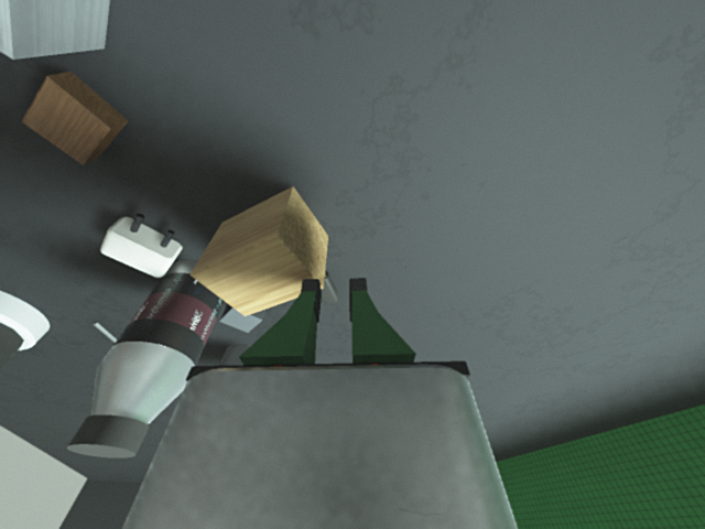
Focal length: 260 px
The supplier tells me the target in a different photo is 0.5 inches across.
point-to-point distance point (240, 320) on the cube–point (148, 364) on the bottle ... 3 inches
